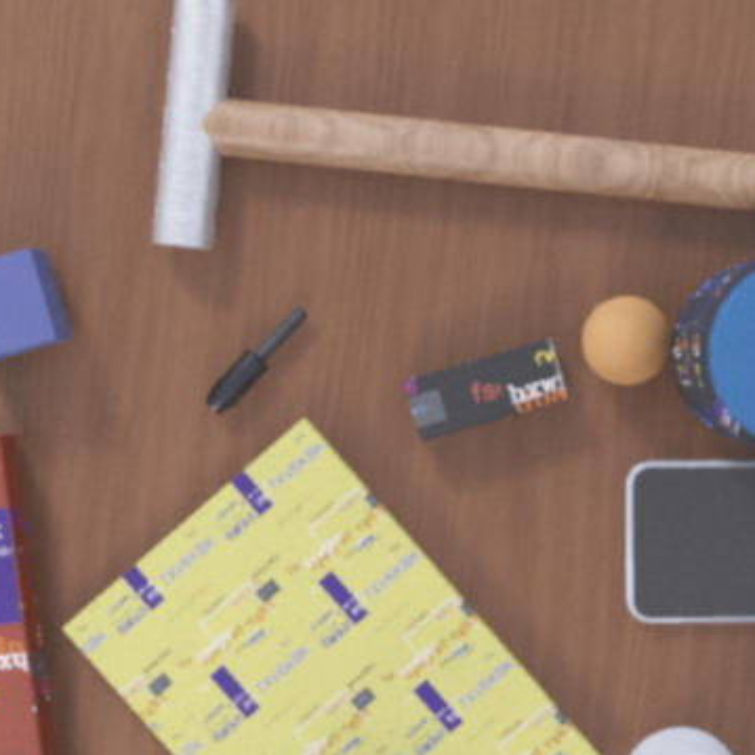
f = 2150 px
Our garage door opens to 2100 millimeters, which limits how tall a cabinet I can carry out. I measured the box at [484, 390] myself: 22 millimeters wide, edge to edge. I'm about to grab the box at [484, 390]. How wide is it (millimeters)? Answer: 22
